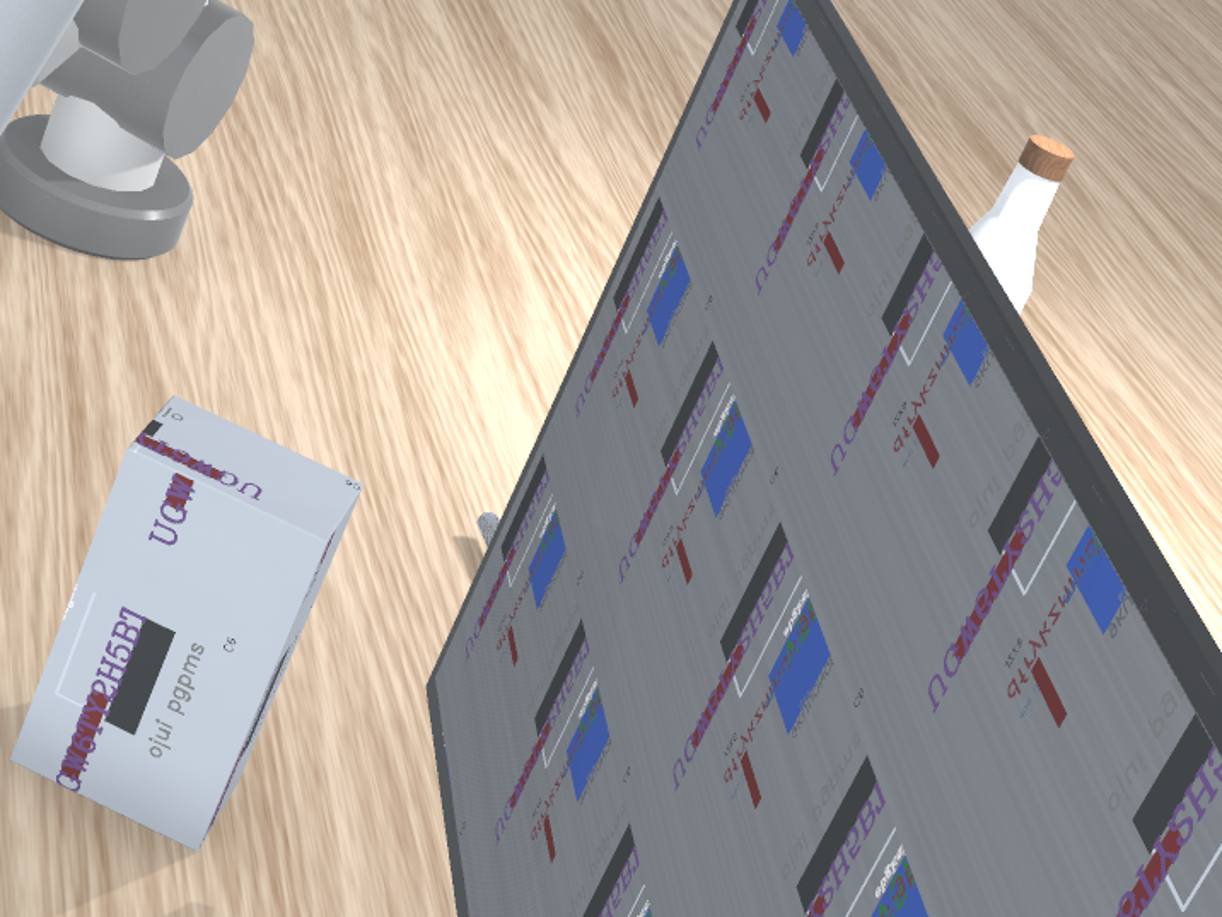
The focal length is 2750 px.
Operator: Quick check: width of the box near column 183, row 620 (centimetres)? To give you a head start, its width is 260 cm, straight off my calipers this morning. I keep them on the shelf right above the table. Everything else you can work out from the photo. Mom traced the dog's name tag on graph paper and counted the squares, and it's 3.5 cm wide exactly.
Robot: 260 cm can't be right. It looks like about 9.4 cm.
